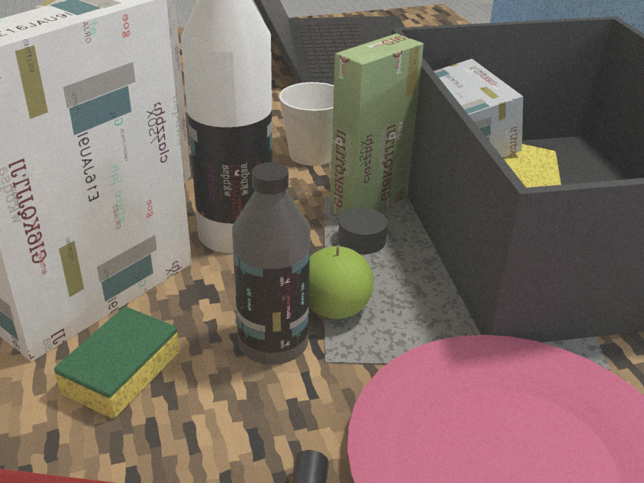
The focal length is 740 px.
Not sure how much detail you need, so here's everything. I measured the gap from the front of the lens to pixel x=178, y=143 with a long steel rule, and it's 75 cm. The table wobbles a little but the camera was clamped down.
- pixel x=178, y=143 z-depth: 75 cm
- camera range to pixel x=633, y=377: 71 cm
